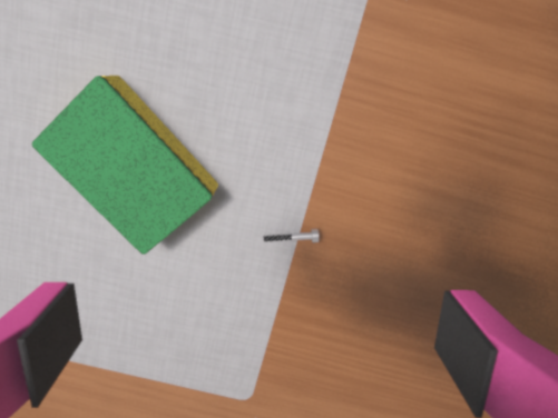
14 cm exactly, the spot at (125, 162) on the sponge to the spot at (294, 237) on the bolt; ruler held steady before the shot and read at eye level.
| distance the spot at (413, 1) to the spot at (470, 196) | 15 cm |
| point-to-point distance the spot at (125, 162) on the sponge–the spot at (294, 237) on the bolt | 14 cm |
